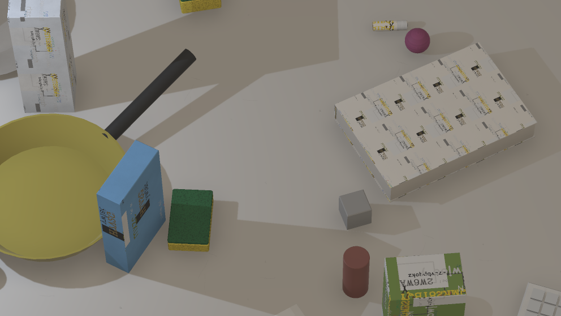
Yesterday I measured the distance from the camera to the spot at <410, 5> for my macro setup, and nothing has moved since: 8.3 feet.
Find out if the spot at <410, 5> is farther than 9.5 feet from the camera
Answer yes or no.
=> no
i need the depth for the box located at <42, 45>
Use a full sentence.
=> The z-distance from the camera to the box located at <42, 45> is 7.7 feet.
